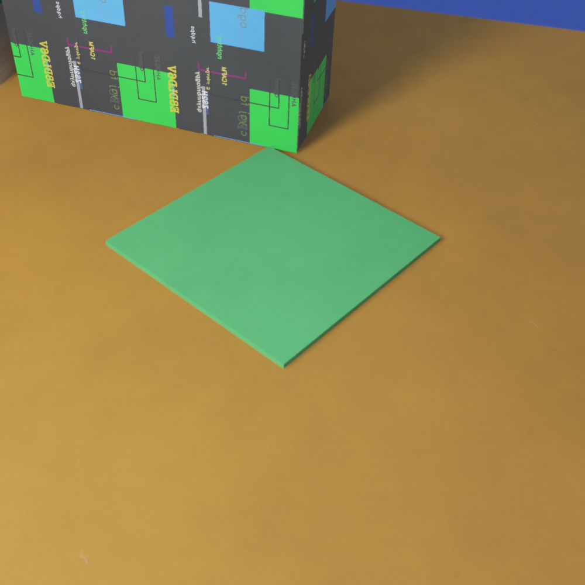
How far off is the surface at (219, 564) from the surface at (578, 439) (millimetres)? Roughly 135 millimetres.
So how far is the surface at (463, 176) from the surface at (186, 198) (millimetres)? Somewhere around 138 millimetres.
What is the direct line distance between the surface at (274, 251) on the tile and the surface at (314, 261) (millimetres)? 18 millimetres
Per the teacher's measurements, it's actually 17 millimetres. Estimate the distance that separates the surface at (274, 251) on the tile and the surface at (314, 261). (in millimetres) The stated value is 17 millimetres.
